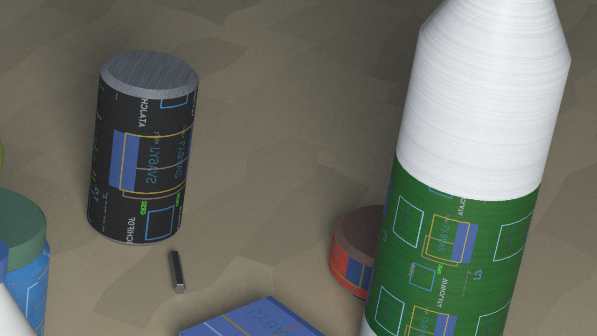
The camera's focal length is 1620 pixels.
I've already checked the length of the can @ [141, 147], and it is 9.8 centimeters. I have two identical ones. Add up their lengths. 19.6 centimeters.
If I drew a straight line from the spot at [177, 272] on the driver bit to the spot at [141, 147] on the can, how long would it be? 6.4 centimeters.
